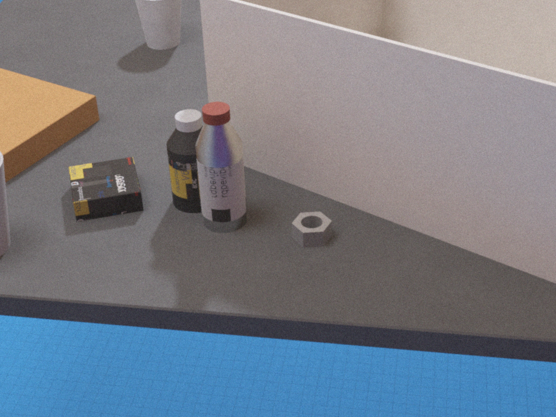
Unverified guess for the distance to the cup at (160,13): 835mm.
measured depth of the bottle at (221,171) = 1073mm.
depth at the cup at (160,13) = 1483mm.
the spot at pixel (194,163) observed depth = 1116mm.
